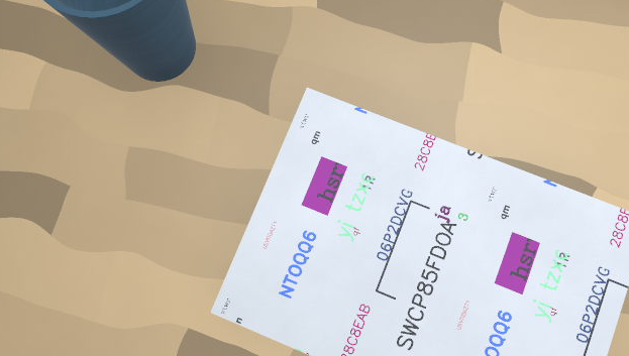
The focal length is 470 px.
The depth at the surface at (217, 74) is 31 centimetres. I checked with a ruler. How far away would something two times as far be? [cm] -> Going by the figure you gave, it's 62 centimetres.
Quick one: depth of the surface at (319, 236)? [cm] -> 27 centimetres from the camera.
